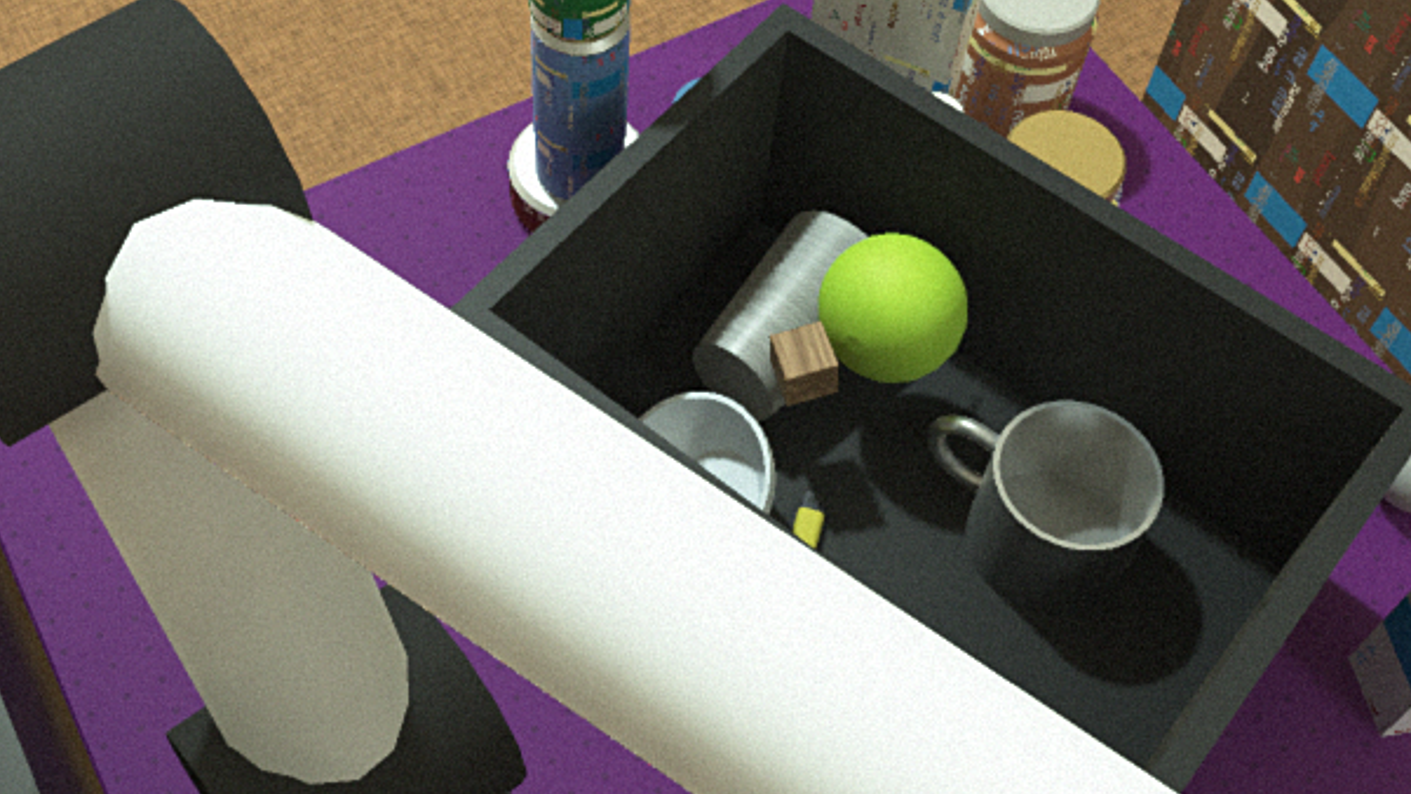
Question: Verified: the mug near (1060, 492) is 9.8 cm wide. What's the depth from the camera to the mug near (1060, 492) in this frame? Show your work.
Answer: Actual size = 9.8 cm (from the question)
Opposite edges: (969, 520), (1162, 494)
Apparent size = sqrt((1162 - 969)**2 + (520 - 494)**2) = 195 px
Focal length ~ 1790 px
Depth = focal length * actual size / apparent size = 1790 * 9.8 / 195 = 90.0 cm
